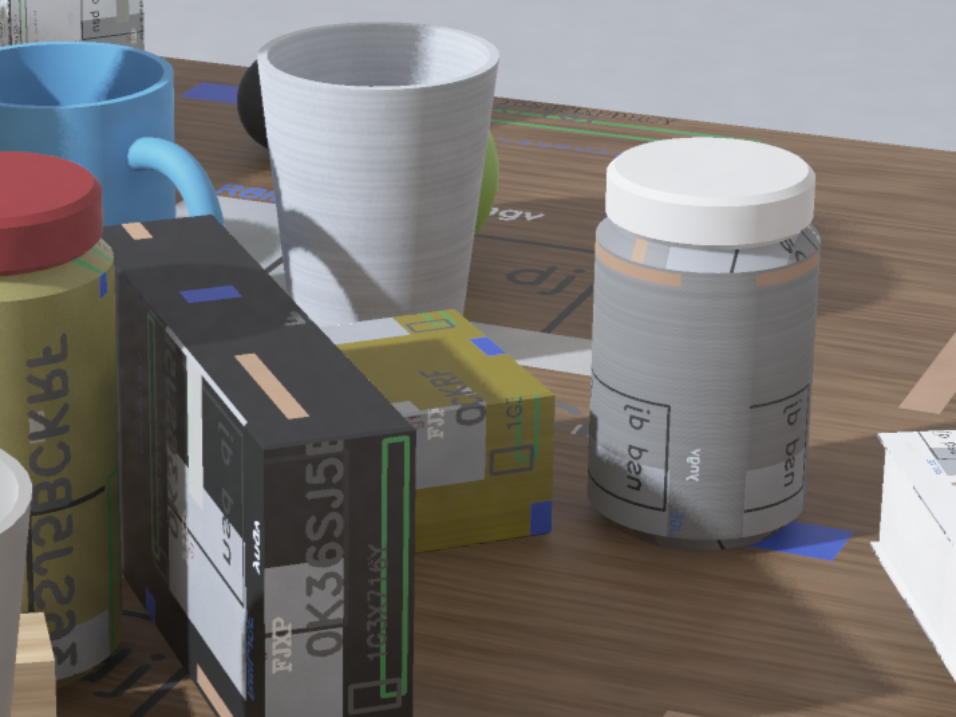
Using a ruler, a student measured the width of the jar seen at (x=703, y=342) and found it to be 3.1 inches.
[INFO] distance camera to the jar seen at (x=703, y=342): 46.6 inches
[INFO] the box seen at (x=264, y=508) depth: 40.2 inches
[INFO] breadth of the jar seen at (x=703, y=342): 3.1 inches
